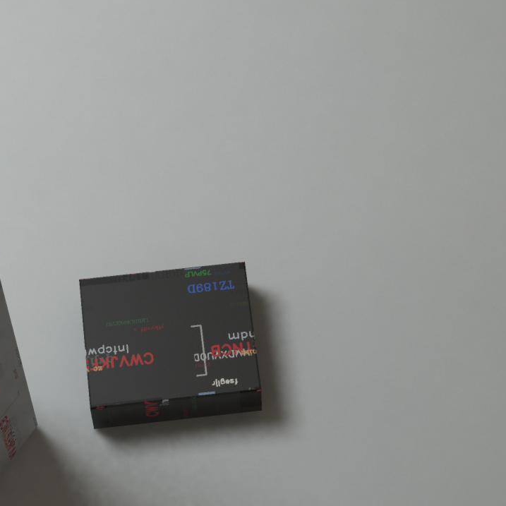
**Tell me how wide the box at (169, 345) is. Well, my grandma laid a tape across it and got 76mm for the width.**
76mm

